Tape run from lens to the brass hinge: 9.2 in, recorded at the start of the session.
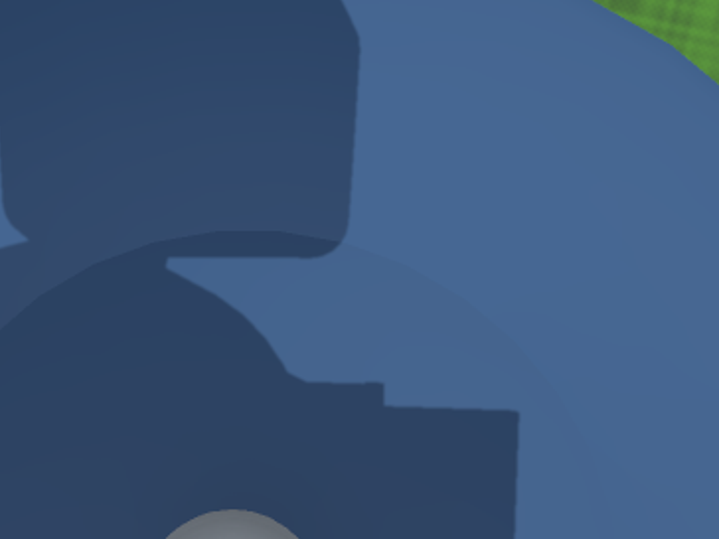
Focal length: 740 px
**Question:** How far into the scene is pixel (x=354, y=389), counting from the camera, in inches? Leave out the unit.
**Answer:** 5.5

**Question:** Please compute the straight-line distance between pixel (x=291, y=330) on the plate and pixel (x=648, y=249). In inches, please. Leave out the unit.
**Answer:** 2.5

